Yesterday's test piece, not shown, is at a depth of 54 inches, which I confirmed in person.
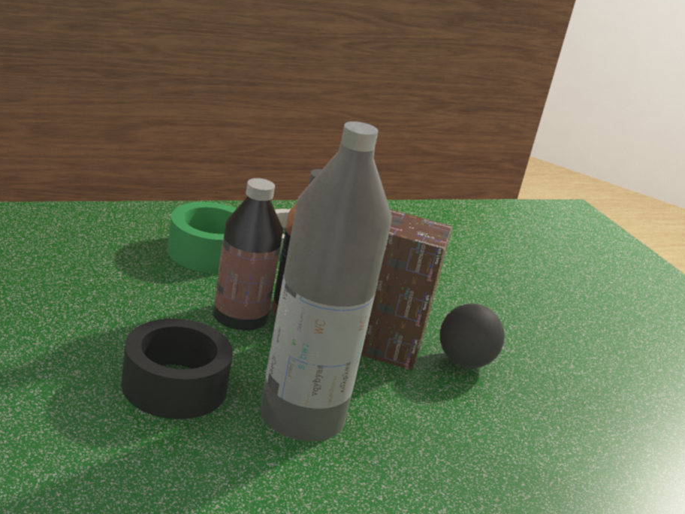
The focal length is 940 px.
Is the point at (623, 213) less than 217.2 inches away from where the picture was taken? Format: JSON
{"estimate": true}
